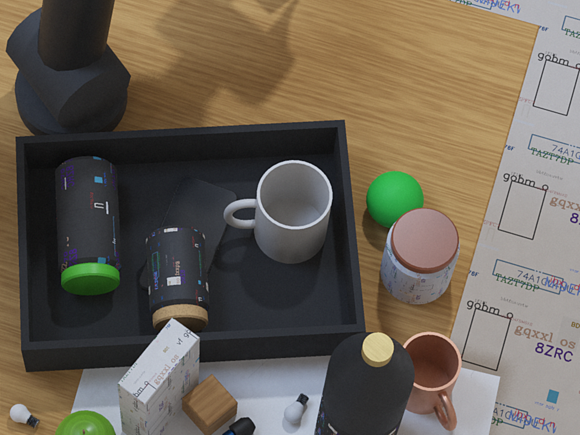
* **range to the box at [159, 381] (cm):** 205
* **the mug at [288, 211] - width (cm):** 10
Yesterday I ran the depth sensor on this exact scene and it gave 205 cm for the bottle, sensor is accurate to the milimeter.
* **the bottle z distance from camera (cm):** 205
